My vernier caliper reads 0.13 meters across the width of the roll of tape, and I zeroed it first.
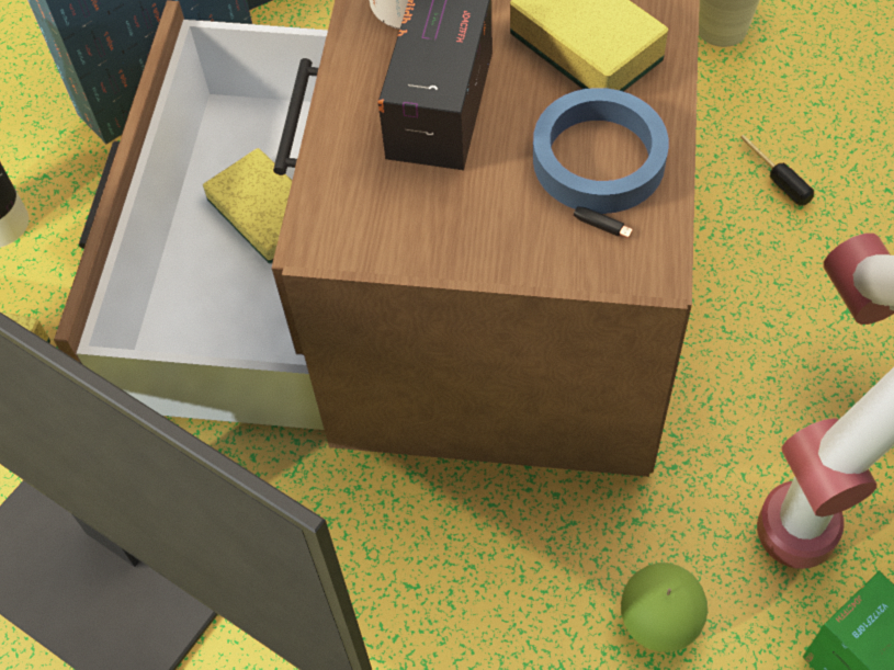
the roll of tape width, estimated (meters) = 0.13
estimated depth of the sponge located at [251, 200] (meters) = 1.675
